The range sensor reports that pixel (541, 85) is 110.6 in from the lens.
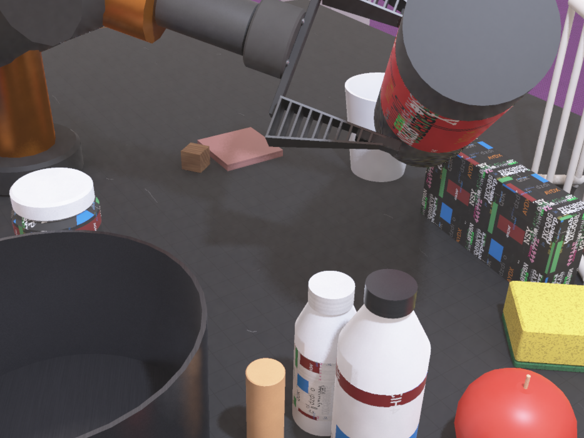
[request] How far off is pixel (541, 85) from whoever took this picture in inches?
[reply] 110.6 in
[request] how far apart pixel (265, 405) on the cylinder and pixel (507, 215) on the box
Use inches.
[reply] 11.9 in
